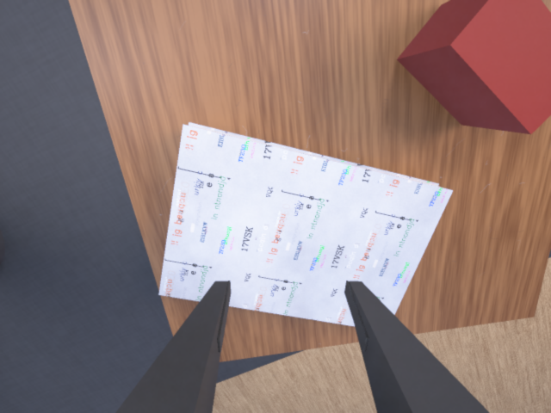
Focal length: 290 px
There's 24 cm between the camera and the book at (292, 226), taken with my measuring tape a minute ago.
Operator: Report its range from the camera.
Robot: 24 cm.
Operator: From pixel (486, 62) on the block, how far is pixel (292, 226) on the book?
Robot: Around 16.1 cm.
